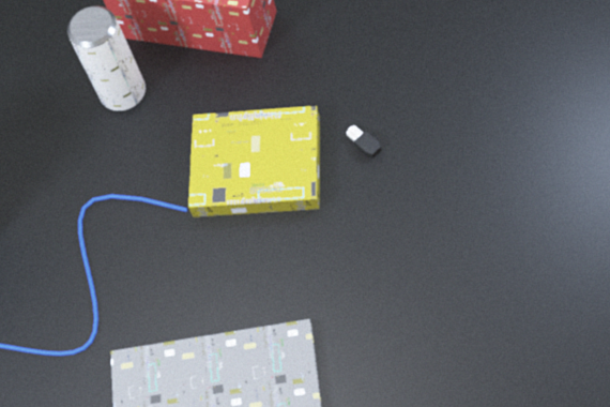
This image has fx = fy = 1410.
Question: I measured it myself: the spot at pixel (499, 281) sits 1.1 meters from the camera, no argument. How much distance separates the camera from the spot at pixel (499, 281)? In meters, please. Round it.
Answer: 1.1

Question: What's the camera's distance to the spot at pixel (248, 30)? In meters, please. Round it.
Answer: 1.2

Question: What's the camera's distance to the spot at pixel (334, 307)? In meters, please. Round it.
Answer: 1.1

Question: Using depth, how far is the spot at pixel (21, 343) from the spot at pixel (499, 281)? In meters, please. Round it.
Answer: 0.4

